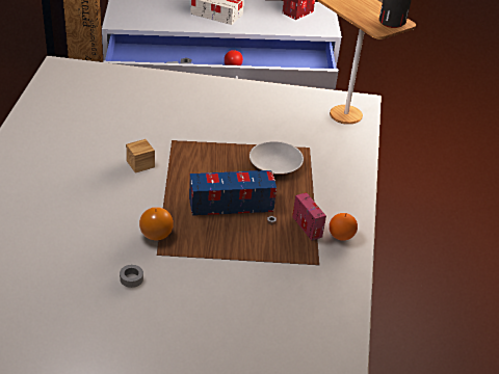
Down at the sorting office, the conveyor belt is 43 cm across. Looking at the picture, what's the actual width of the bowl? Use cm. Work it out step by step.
Distance ≈ 205.6 cm
Endpoints: (250, 157), (303, 157)
Apparent span = 303 - 250 = 53 px
Focal length ≈ 800 px
Physical span = distance * apparent span / focal length = 205.6 * 53 / 800 = 13.6 cm
